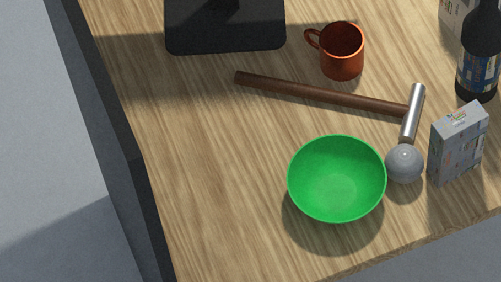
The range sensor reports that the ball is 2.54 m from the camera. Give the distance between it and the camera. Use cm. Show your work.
Distance ≈ 254.0 cm (given)
There's nothing to calculate: the depth is 254.0 cm.
